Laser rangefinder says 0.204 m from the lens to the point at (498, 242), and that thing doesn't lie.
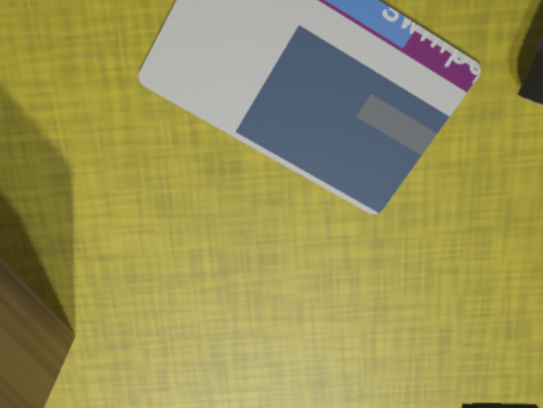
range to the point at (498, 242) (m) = 0.204
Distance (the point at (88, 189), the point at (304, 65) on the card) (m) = 0.077
